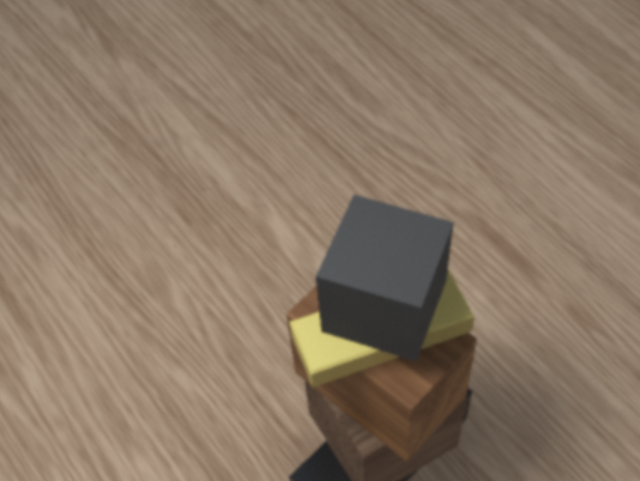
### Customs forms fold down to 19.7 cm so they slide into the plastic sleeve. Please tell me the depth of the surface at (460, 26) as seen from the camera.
Roughly 63.2 cm

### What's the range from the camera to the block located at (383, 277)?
Roughly 29.9 cm

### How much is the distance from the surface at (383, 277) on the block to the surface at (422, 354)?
Roughly 5.1 cm

